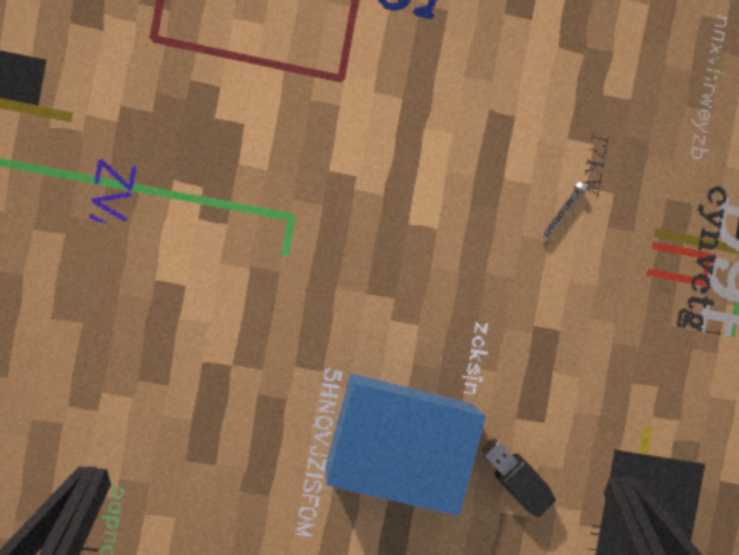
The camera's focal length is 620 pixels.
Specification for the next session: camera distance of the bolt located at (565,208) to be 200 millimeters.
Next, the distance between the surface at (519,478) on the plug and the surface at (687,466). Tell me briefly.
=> Straight line: 79 millimeters.
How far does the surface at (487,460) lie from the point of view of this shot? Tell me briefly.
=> Close to 256 millimeters.
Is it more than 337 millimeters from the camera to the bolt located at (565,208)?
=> no
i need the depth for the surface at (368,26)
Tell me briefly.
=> 247 millimeters.
